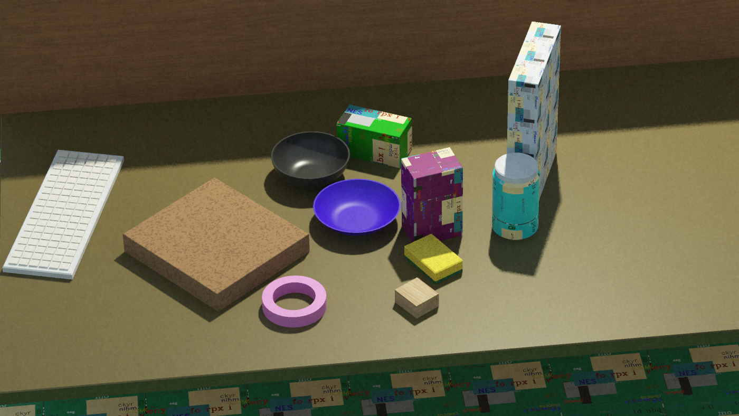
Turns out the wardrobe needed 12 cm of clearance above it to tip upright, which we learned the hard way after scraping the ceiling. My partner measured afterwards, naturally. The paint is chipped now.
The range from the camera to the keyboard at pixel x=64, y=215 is 464 cm.
